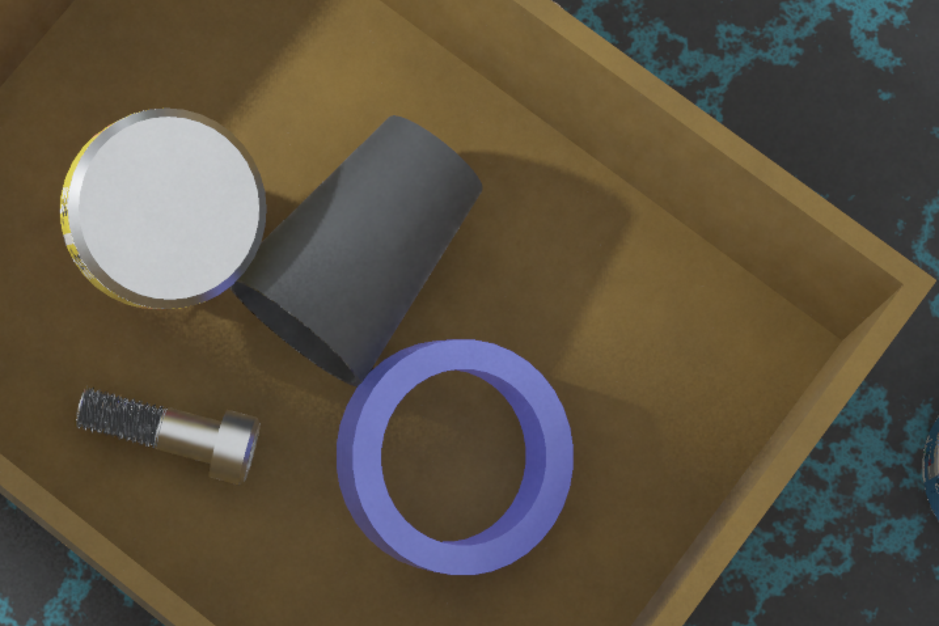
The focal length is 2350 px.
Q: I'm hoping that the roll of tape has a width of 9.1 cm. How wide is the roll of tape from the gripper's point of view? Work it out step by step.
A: Distance ≈ 101.9 cm
Endpoints: (337, 457), (572, 457)
Size in the image = 572 − 337 = 235 px
True size = distance × size in the image / focal length = 101.9 × 235 / 2350 = 10.2 cm
